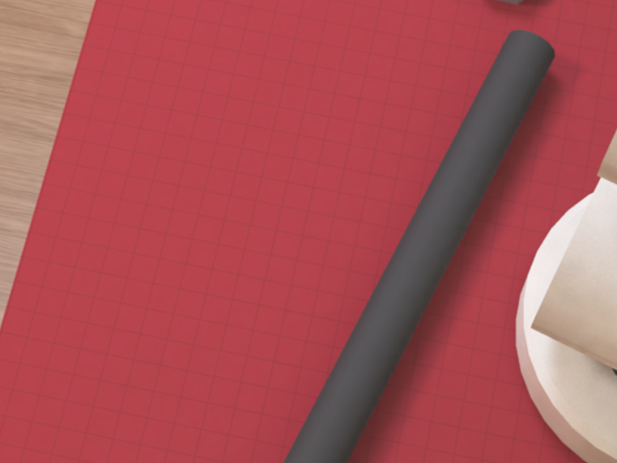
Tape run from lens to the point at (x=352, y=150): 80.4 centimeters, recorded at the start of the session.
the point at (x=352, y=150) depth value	80.4 centimeters
